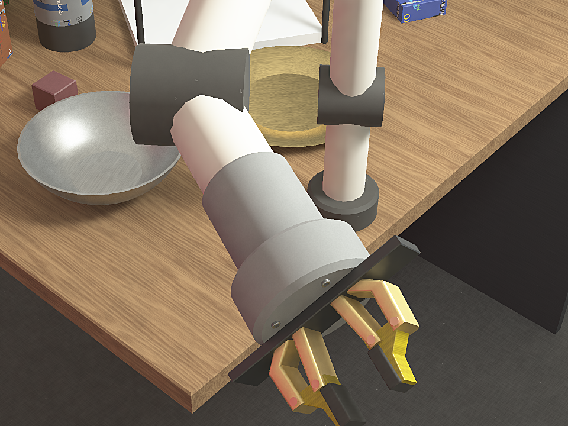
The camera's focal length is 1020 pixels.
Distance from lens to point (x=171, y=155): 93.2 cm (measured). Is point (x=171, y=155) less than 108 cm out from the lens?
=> yes
